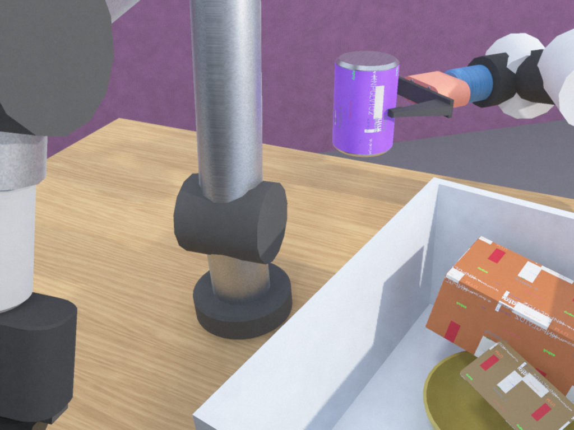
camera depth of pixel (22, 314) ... 33 cm.
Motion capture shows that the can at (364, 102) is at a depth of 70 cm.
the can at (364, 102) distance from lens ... 70 cm.
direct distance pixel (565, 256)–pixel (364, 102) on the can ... 27 cm.
